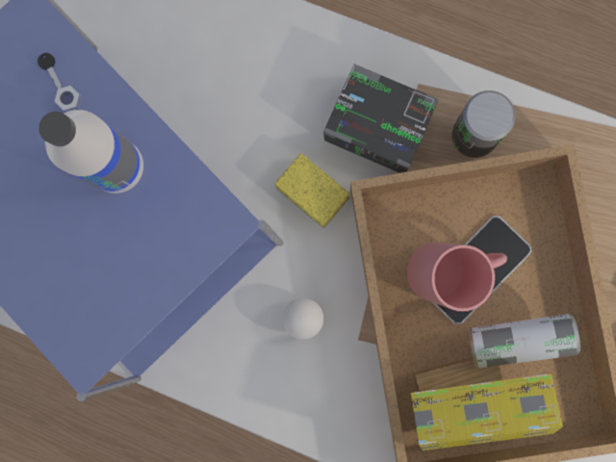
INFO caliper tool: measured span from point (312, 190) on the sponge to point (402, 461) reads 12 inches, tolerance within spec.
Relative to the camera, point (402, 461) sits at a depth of 32 inches.
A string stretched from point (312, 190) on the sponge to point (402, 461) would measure 12 inches.
